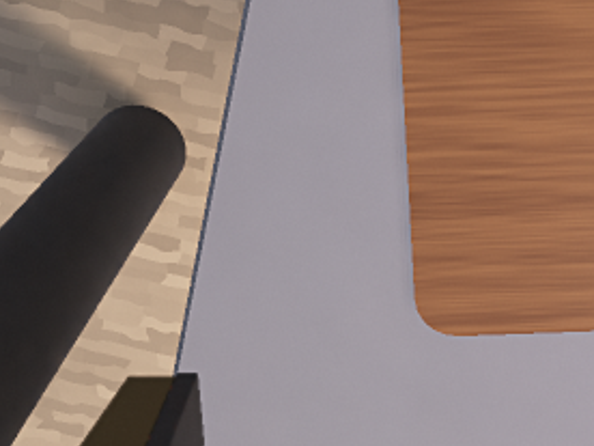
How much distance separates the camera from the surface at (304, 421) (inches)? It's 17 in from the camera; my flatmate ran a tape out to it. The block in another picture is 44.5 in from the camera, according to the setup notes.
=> 17
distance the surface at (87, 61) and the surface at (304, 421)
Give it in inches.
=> 25.8
